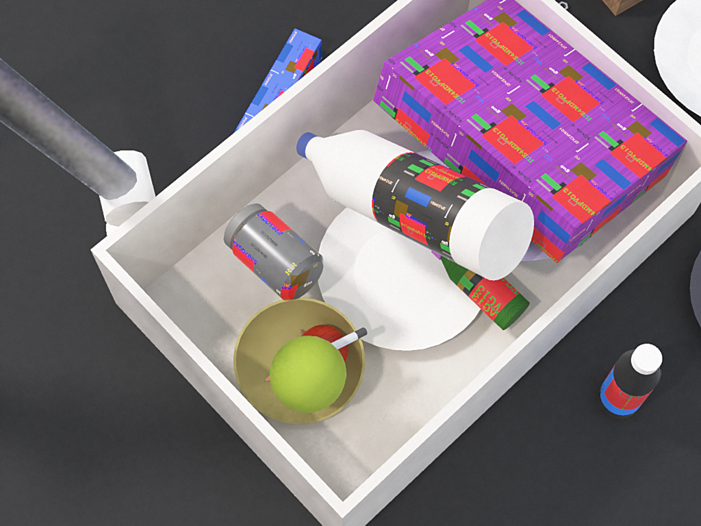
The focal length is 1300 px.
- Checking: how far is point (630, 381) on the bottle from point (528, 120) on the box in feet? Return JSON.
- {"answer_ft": 1}
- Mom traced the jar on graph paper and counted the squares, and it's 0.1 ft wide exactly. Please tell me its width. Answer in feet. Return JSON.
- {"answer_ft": 0.1}
